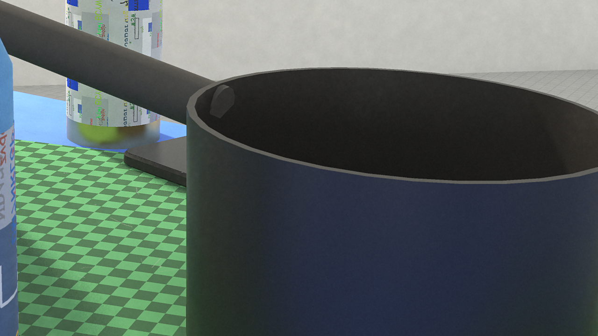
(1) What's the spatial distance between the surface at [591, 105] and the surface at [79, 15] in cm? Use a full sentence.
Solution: The Euclidean distance from the surface at [591, 105] to the surface at [79, 15] measures 356.2 cm.
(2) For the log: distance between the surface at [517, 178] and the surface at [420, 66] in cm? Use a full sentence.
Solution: The surface at [517, 178] and the surface at [420, 66] are 389.3 cm apart.
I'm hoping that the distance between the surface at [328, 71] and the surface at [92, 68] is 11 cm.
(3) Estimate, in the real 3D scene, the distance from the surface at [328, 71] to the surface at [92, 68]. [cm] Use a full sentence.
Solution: Between the surface at [328, 71] and the surface at [92, 68], the distance is 10.6 cm.
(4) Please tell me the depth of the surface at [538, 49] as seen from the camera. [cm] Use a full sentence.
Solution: The surface at [538, 49] has a depth from the camera of 451.8 cm.
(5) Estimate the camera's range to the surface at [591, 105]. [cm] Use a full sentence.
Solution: The distance from the camera to the surface at [591, 105] is 397.6 cm.
